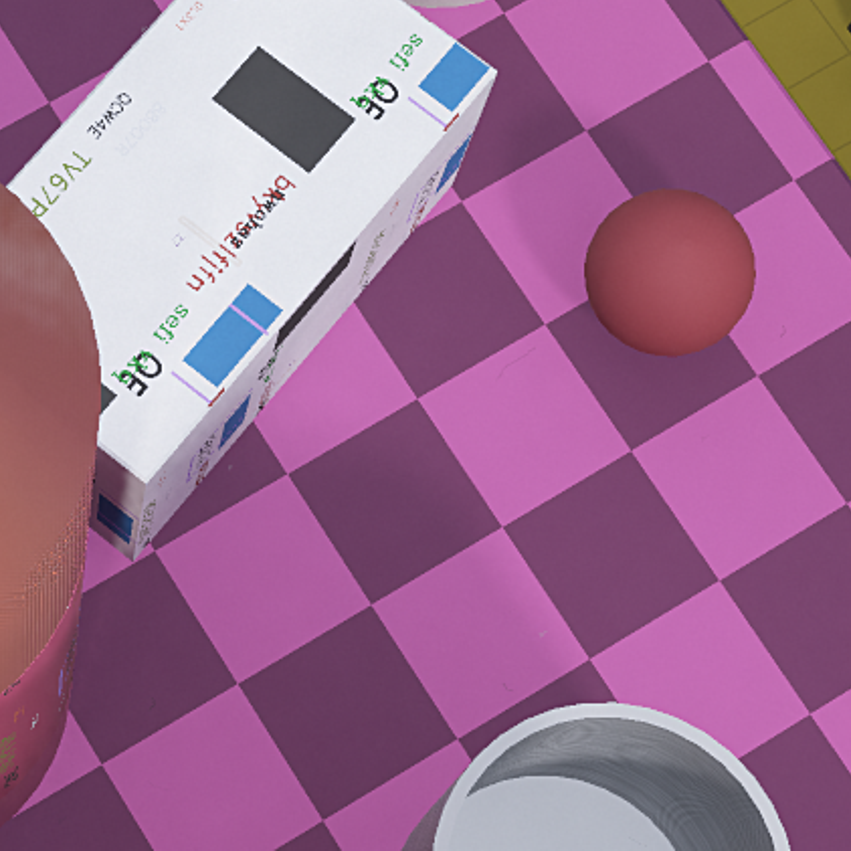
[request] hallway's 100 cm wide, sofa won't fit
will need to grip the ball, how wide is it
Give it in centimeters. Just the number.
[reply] 3.9
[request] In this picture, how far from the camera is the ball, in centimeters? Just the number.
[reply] 66.4
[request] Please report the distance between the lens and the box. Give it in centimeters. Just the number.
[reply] 63.3
